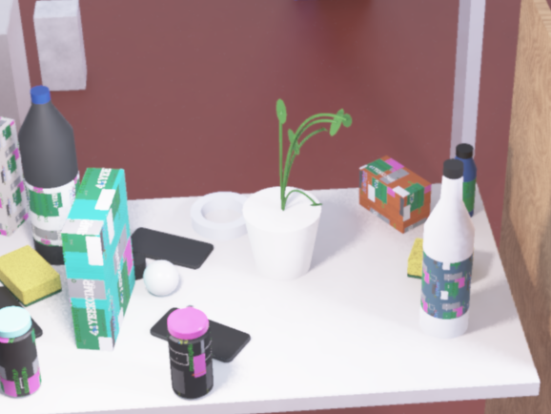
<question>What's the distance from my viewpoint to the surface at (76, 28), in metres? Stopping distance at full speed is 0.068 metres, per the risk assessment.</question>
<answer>approx. 4.38 metres</answer>
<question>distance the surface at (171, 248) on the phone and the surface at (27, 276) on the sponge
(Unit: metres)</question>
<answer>approx. 0.25 metres</answer>
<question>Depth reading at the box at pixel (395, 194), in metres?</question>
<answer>approx. 2.39 metres</answer>
